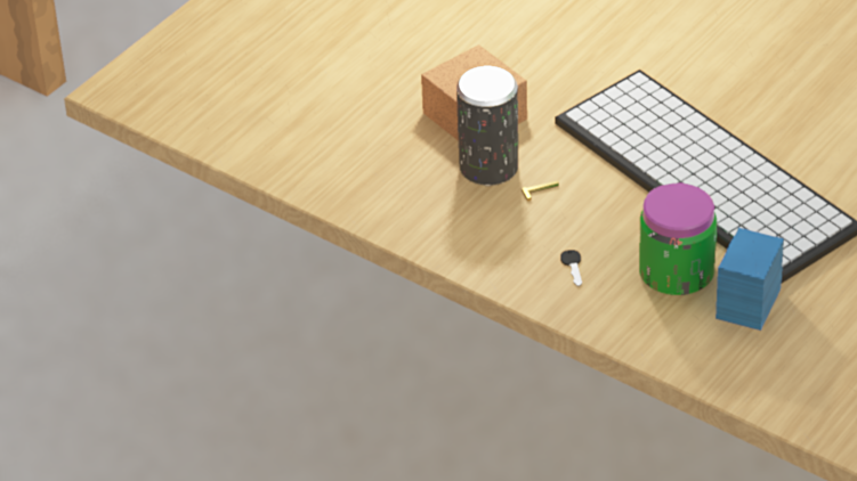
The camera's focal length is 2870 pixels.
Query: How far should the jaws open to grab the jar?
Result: 0.08 m.
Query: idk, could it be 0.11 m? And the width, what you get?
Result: 0.08 m.
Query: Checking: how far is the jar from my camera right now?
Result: 2.97 m.
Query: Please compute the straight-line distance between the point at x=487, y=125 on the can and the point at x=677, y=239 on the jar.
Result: 0.26 m.
